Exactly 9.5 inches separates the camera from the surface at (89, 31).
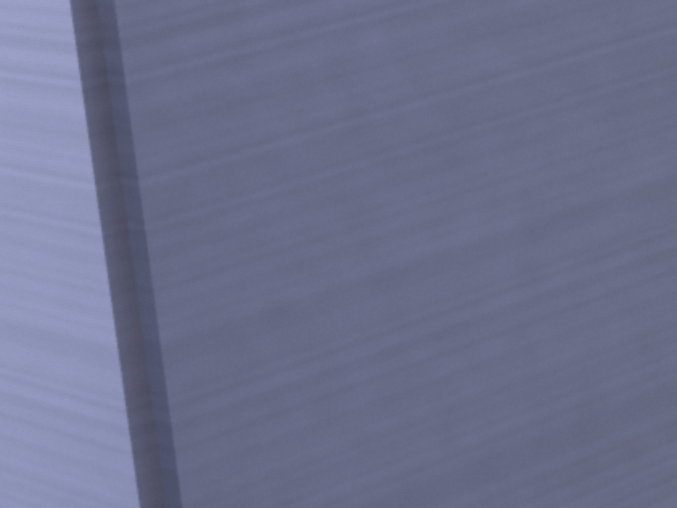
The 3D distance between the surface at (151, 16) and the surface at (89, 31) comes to 0.2 inches.
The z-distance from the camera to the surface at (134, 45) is 9.5 inches.
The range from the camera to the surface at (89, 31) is 9.5 inches.
